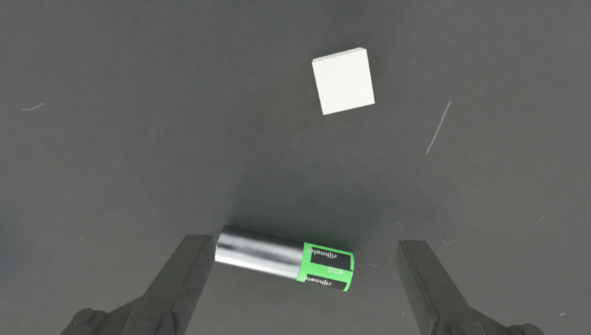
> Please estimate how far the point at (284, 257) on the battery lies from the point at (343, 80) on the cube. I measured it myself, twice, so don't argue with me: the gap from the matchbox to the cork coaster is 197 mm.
The Euclidean distance from the point at (284, 257) on the battery to the point at (343, 80) on the cube measures 84 mm.
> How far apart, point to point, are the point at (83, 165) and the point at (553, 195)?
Straight-line distance, the point at (83, 165) to the point at (553, 195): 221 mm.
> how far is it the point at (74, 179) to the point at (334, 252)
In the real scene, the point at (74, 179) and the point at (334, 252) are separated by 134 mm, point to point.
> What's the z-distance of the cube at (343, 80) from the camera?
Along the camera's viewing axis, the cube at (343, 80) is 116 mm out.
